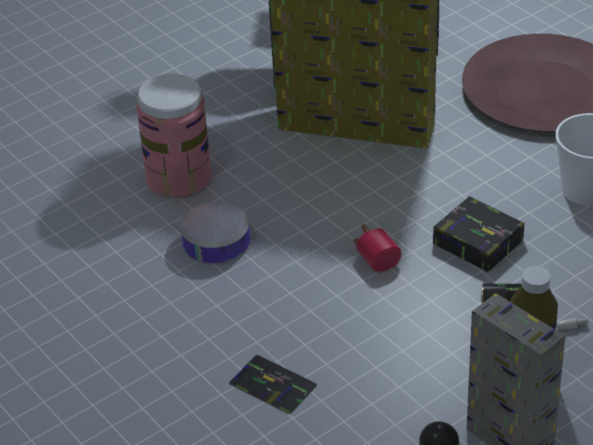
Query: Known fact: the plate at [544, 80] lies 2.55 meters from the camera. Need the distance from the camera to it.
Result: 2.55 meters.
